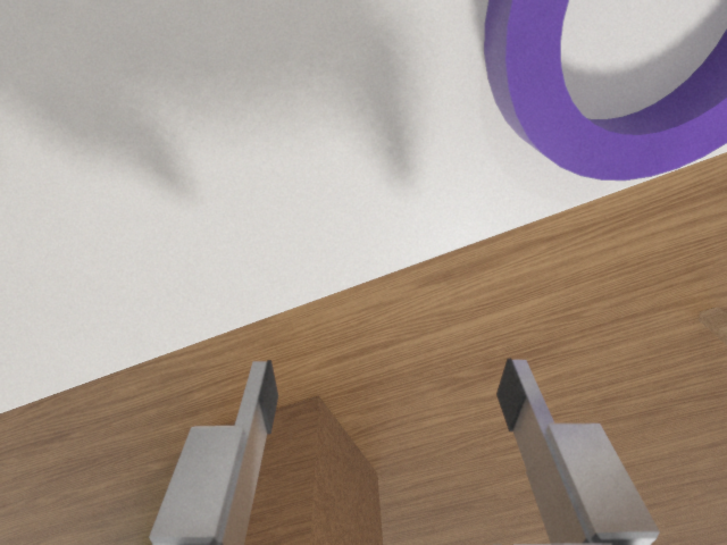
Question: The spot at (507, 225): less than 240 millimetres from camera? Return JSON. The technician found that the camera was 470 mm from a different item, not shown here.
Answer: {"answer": true}

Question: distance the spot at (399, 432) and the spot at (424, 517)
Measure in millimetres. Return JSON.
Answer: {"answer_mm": 659}

